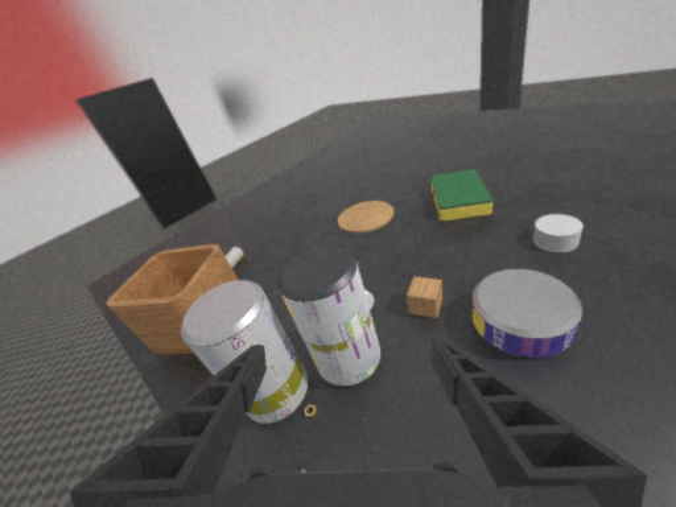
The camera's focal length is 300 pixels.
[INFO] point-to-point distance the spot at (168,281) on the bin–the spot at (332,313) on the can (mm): 307
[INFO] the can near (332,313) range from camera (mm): 227
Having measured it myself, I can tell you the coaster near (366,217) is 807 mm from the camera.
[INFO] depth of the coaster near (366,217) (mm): 807
